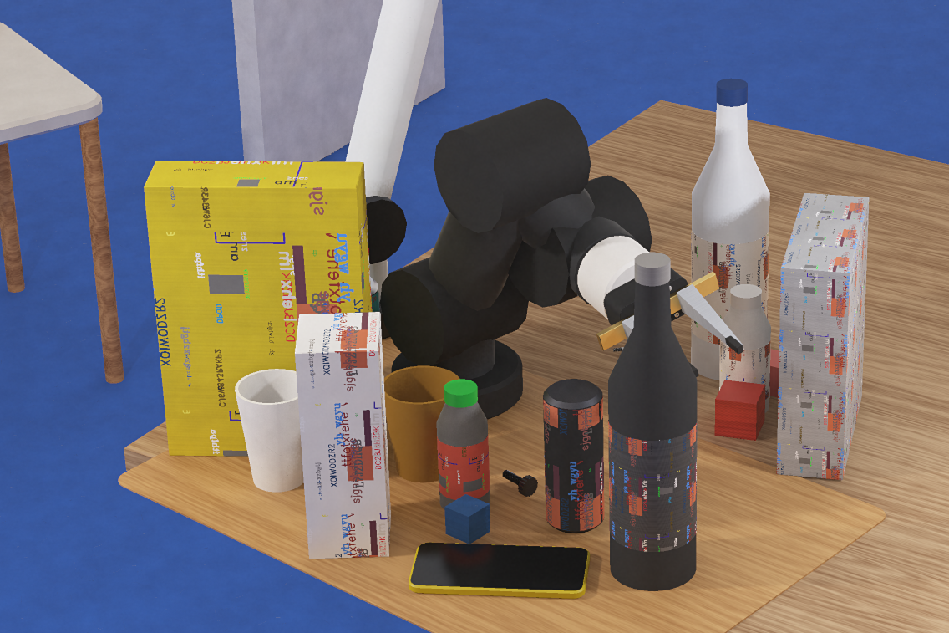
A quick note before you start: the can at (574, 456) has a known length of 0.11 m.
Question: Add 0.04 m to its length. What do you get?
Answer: That would be 0.15 m.

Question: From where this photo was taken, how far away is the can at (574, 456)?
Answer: It's 1.92 m away.

